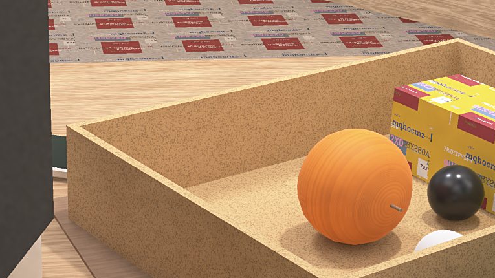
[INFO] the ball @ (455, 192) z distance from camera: 100.9 cm
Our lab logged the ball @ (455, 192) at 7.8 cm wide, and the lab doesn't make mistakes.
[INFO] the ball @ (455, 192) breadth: 7.8 cm
